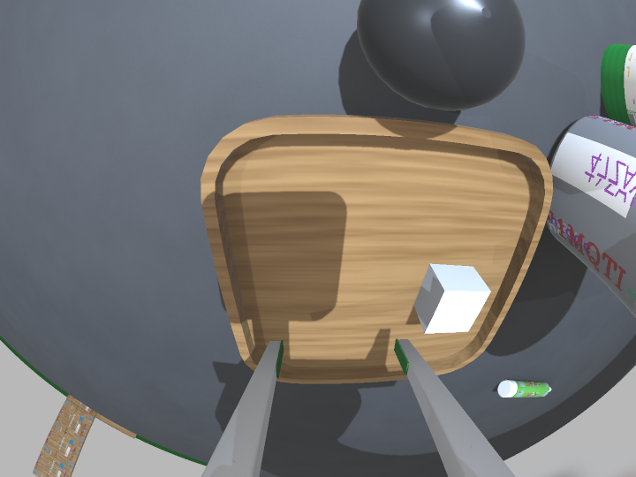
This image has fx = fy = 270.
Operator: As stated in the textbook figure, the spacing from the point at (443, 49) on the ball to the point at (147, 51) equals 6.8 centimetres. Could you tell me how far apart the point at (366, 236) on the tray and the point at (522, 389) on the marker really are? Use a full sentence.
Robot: Taking depth into account, the point at (366, 236) on the tray and the point at (522, 389) on the marker are 15.4 centimetres apart.
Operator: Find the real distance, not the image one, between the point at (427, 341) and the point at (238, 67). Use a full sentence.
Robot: From the point at (427, 341) to the point at (238, 67) it is 10.9 centimetres.
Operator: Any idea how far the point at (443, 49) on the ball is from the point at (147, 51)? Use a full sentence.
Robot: The 3D distance between the point at (443, 49) on the ball and the point at (147, 51) comes to 6.8 centimetres.
